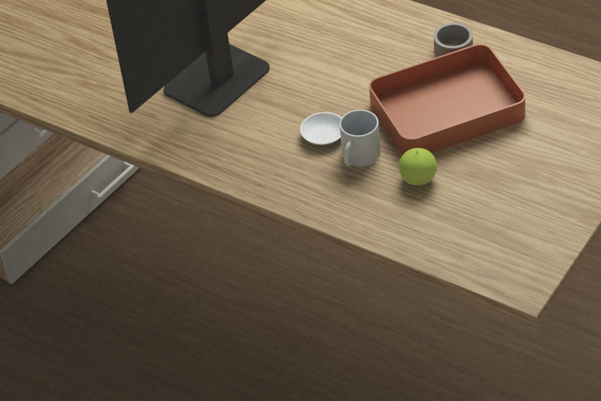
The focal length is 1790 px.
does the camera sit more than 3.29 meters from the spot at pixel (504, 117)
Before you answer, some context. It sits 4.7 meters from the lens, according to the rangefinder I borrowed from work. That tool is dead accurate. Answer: yes
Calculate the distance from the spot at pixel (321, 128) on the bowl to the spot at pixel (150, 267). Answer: 1.3 meters
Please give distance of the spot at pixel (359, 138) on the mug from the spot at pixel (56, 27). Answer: 1.09 meters
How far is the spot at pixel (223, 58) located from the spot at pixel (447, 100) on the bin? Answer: 0.62 meters
